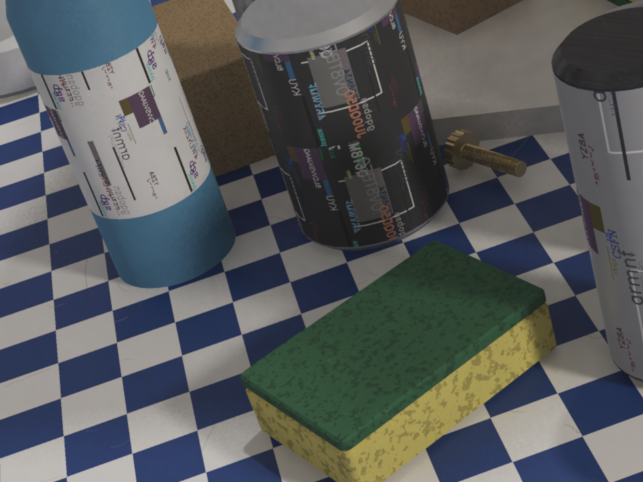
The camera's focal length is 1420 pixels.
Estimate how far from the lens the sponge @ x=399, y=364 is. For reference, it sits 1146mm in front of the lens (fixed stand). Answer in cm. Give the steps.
Depth = 114.6 cm (your figure)
So the depth is 114.6 cm.
